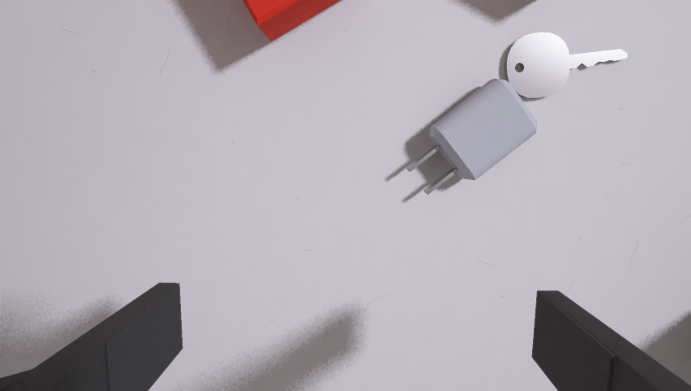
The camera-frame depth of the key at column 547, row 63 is 18.2 centimeters.
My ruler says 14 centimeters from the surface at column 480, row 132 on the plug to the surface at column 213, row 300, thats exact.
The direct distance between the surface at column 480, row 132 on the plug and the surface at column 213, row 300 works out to 14 centimeters.
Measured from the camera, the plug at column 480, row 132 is 16.7 centimeters away.
